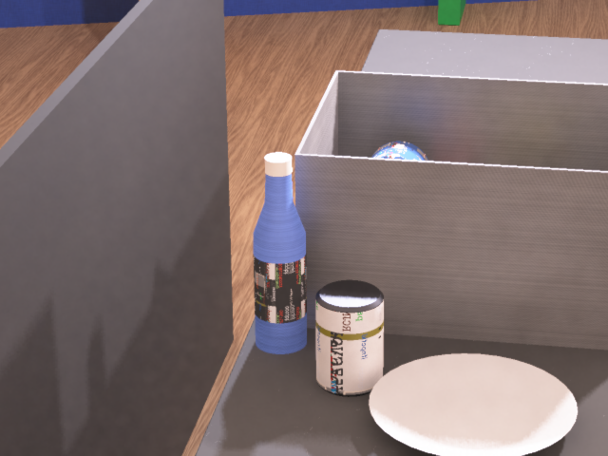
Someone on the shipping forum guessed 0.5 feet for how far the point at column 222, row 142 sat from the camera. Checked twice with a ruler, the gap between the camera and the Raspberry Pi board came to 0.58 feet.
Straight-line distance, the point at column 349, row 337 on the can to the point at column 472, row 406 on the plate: 0.5 feet.
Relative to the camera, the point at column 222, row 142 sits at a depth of 10.2 feet.
